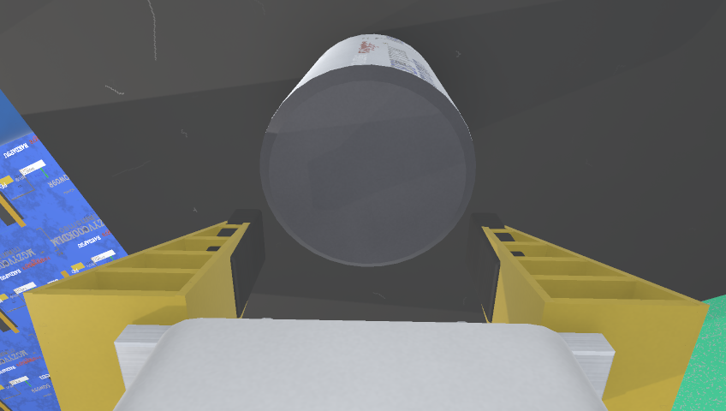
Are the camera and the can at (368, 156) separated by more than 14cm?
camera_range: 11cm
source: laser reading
No.
